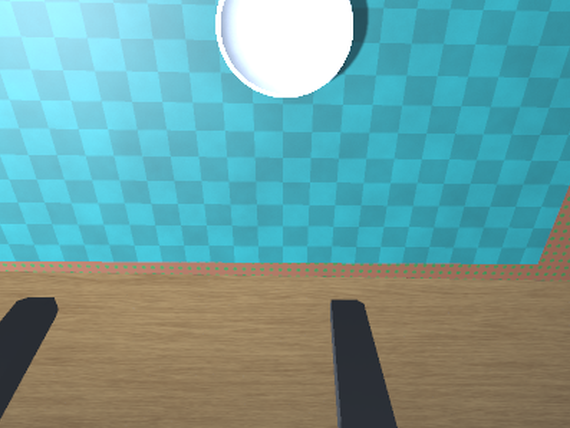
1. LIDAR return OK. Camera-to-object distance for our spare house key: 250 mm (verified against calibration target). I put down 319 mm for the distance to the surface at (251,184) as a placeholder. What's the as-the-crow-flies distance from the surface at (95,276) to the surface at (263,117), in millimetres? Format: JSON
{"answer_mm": 1183}
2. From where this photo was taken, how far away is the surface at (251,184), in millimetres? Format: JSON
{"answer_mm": 415}
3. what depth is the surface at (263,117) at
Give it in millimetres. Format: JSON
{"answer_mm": 381}
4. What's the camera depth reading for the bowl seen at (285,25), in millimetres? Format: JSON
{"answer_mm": 338}
